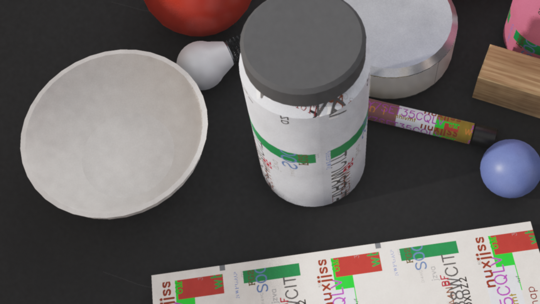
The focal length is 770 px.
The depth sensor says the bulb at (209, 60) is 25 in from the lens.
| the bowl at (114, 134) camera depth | 26 in |
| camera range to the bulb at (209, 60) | 25 in |
